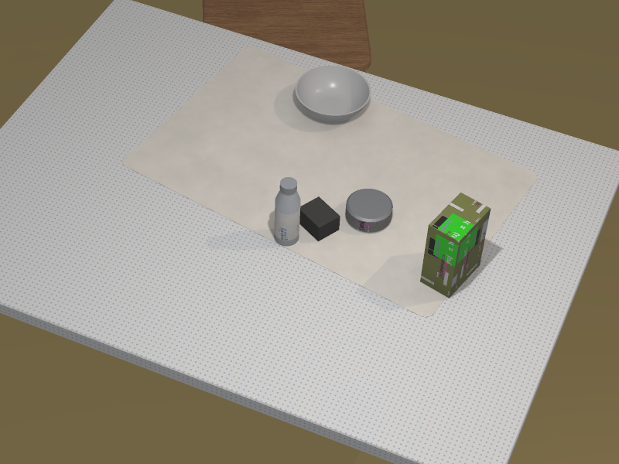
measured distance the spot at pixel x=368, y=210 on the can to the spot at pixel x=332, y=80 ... 0.4 metres.
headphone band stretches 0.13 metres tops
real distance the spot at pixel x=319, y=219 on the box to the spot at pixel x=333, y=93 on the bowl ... 0.4 metres.
